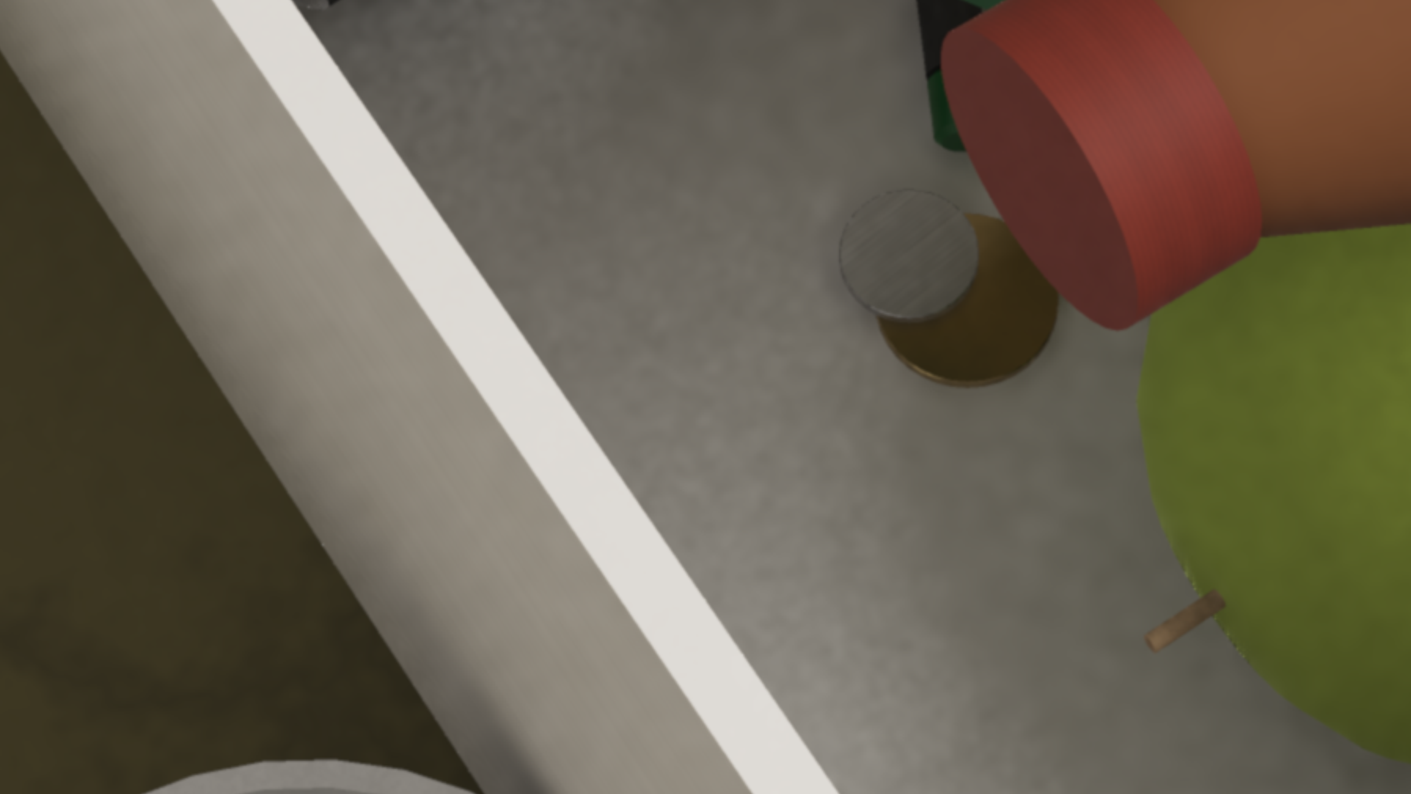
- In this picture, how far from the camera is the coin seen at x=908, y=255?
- 52.4 cm
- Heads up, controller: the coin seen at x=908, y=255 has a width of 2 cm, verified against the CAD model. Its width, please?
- 2 cm
